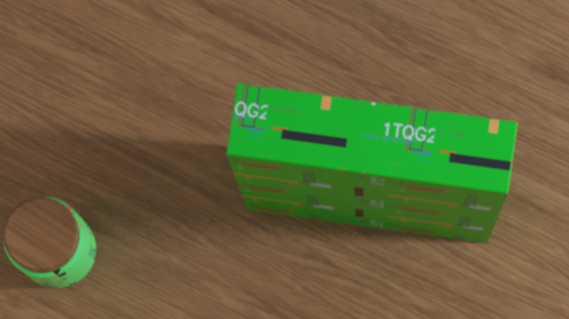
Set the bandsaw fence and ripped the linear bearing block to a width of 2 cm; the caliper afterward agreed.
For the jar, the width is 6 cm.
